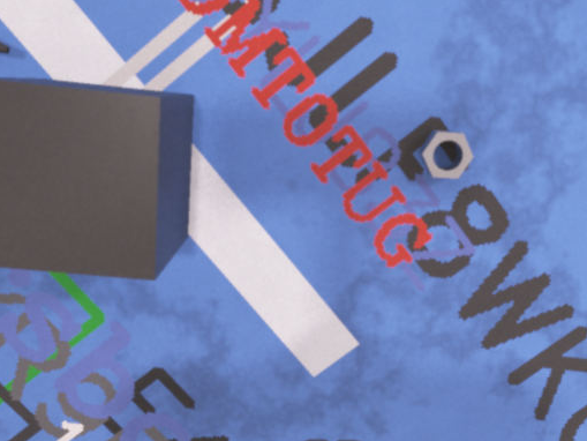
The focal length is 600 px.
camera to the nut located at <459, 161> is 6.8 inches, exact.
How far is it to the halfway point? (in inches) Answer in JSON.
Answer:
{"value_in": 3.4}
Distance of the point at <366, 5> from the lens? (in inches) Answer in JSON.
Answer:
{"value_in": 6.7}
